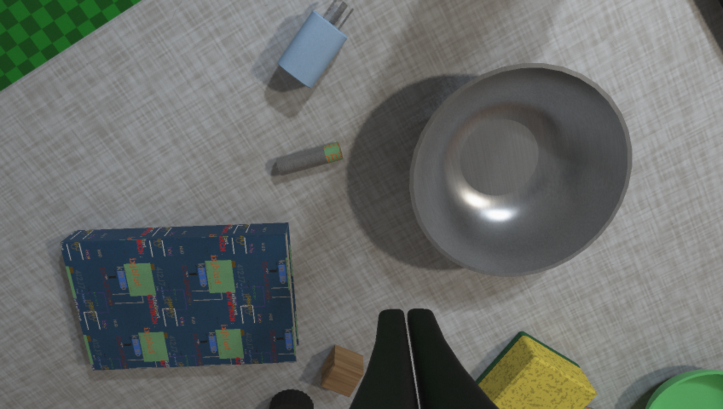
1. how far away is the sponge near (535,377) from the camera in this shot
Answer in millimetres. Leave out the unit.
431
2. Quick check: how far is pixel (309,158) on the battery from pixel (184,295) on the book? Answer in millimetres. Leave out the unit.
152
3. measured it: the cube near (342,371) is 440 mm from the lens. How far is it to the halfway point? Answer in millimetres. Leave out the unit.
220
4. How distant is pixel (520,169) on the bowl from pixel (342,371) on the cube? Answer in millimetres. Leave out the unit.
227
